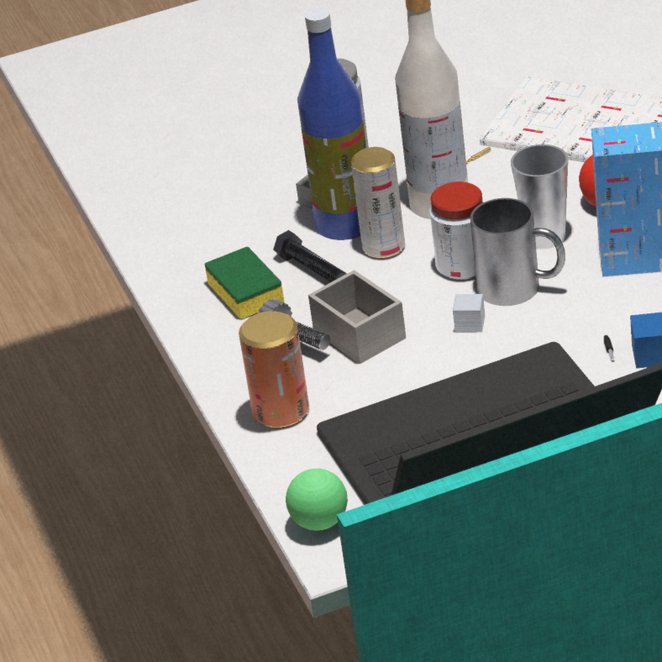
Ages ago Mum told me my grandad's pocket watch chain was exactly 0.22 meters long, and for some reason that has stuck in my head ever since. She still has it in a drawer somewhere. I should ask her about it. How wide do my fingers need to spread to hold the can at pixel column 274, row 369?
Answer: 0.06 meters.
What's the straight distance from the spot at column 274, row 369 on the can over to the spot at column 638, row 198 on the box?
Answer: 0.49 meters.
